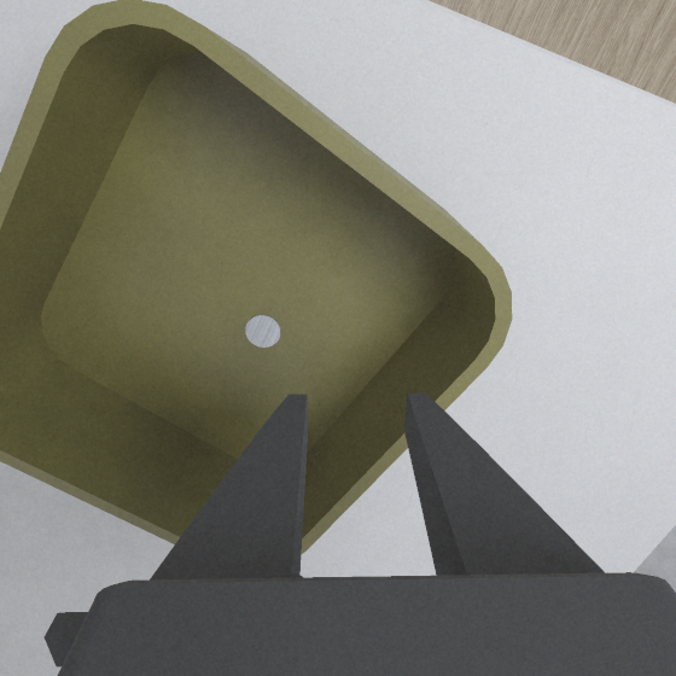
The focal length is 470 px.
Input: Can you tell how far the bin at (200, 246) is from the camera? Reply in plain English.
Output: 25.3 centimetres from the camera.
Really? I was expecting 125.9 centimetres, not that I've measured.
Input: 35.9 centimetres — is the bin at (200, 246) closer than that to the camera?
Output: Yes.
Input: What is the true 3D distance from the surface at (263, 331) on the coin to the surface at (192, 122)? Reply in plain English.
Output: approx 11.3 centimetres
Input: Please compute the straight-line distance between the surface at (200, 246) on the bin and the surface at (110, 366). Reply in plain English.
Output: Roughly 9.8 centimetres.
